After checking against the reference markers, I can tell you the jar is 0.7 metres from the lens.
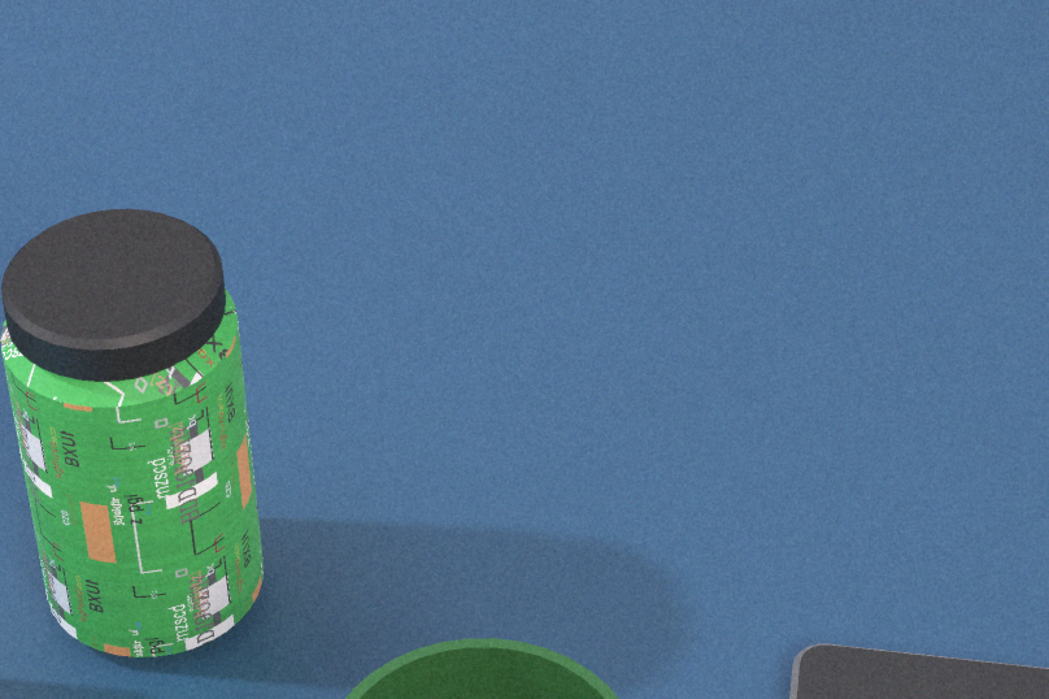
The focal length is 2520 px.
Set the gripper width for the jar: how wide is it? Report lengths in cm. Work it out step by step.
Depth = 70.0 cm (from the question)
Edges: (19, 451), (247, 413)
Size in the image = √((247 − 19)² + (451 − 413)²) = 231 px
True size = depth × size in the image ÷ focal length = 70.0 × 231 ÷ 2520 = 6.4 cm
